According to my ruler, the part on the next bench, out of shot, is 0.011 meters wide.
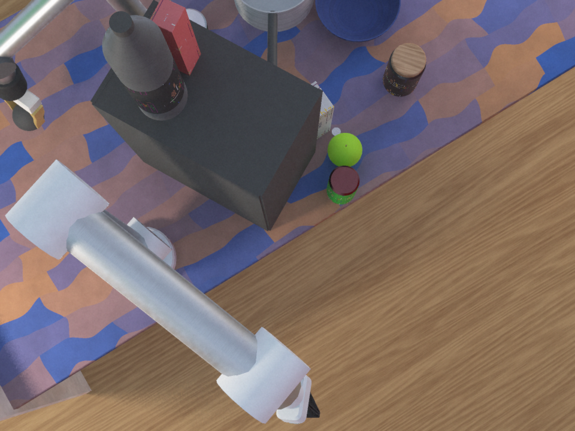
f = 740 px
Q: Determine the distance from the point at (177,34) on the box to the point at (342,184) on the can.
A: 0.581 meters
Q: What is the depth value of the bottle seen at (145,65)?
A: 1.032 meters
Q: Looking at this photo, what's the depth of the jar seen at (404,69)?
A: 1.598 meters
